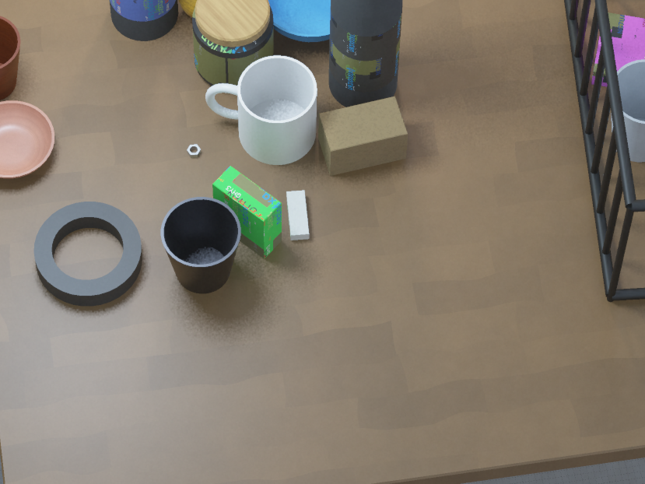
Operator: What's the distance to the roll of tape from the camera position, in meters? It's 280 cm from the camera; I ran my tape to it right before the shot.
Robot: 2.8 meters
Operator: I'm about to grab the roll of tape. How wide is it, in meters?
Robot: 0.11 meters
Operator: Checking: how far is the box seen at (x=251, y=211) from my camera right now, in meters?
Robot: 2.77 meters
